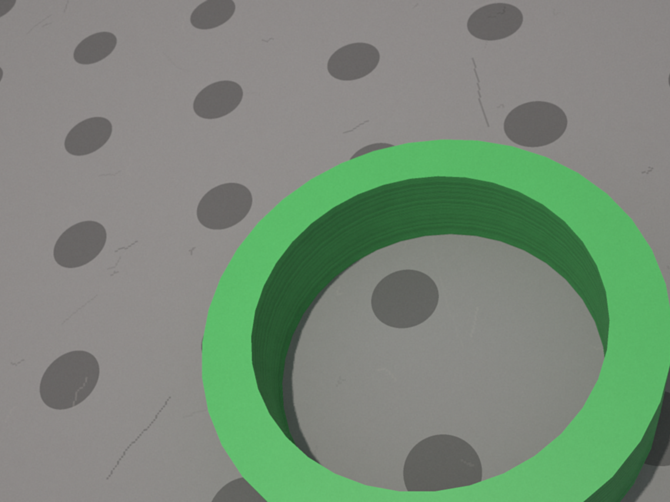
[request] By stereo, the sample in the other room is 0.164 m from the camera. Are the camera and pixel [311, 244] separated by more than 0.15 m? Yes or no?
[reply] yes
